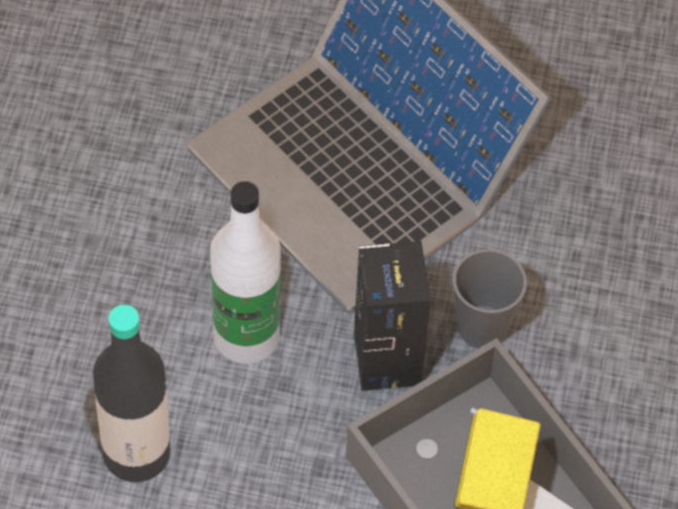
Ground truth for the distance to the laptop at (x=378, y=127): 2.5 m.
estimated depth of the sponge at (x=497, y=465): 2.2 m.
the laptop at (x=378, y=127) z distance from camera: 2.5 m.
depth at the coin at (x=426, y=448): 2.3 m.
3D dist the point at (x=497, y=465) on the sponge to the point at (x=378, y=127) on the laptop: 0.4 m.
